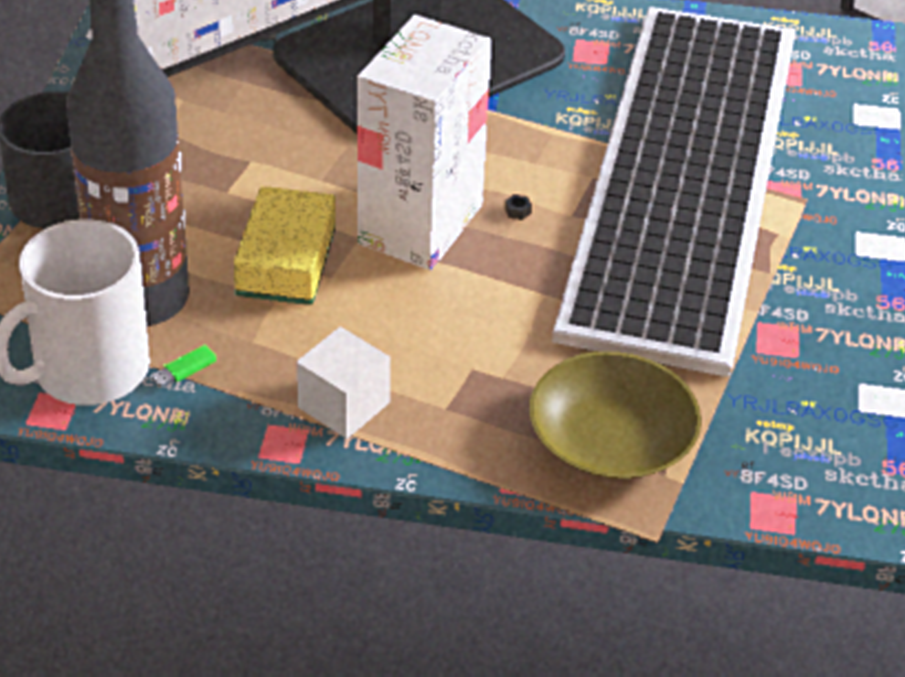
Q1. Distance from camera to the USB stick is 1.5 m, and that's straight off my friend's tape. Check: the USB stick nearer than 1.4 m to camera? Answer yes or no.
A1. No

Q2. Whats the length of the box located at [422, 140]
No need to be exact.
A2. Around 0.2 m

